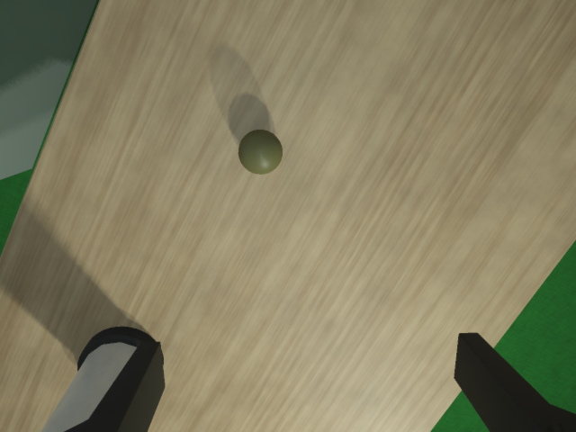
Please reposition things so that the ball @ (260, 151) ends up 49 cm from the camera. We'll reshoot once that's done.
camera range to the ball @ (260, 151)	36 cm
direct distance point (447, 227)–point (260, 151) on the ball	23 cm
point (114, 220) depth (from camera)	41 cm
